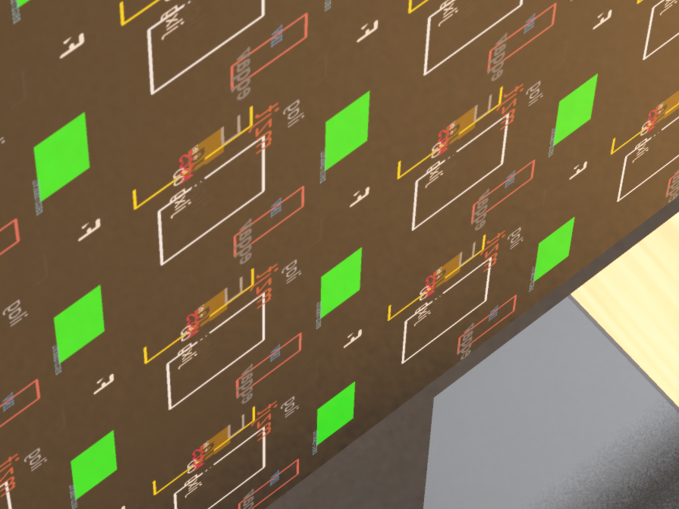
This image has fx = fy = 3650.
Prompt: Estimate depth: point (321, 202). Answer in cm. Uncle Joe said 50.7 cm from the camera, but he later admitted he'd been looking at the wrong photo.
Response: 68.2

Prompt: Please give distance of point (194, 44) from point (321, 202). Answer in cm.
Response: 9.3

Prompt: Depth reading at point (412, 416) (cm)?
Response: 84.5

